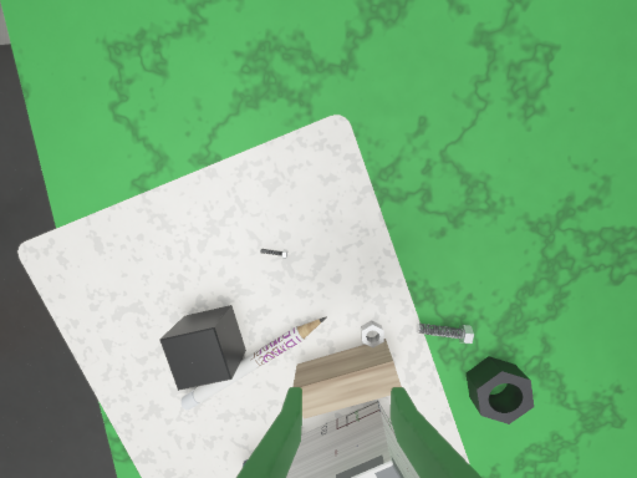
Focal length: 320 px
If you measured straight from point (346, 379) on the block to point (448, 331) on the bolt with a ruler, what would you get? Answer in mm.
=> Approx. 83 millimetres.
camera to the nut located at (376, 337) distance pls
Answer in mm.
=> Approx. 247 millimetres.
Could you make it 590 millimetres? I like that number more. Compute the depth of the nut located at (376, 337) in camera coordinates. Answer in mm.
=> Approx. 247 millimetres.
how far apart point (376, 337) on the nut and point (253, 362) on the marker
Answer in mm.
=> Approx. 96 millimetres.
